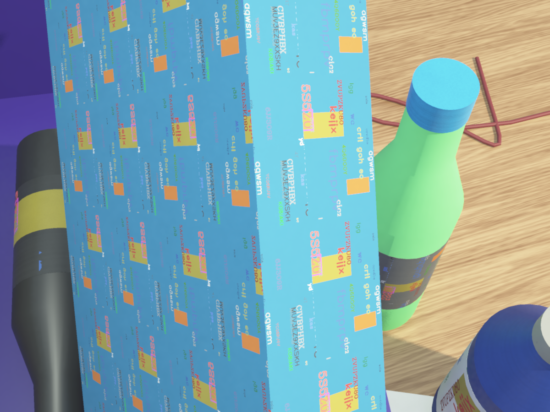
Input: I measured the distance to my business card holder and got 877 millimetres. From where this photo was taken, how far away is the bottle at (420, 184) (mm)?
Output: 358 millimetres.
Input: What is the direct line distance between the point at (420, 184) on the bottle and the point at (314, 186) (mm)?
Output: 112 millimetres.
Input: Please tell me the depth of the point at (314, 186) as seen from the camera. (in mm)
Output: 262 millimetres.
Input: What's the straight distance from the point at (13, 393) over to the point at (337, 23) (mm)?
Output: 345 millimetres.
